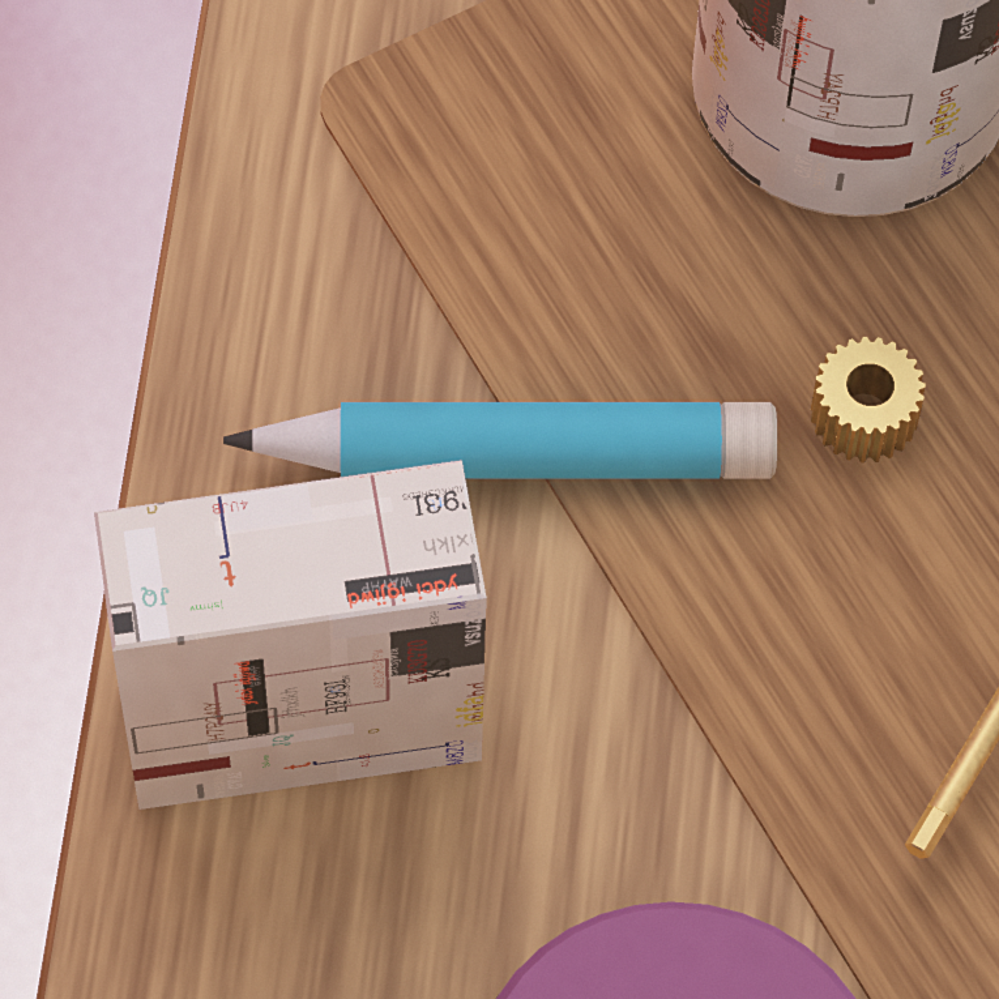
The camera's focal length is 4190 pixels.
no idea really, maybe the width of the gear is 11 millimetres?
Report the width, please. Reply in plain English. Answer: The true width of the gear is 23 millimetres.
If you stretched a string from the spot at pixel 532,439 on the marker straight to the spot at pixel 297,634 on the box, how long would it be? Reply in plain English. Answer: Between the spot at pixel 532,439 on the marker and the spot at pixel 297,634 on the box, the distance is 110 millimetres.
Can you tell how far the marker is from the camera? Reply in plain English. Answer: Along the camera's viewing axis, the marker is 923 millimetres out.
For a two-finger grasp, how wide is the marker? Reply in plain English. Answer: The marker measures 16 millimetres across.
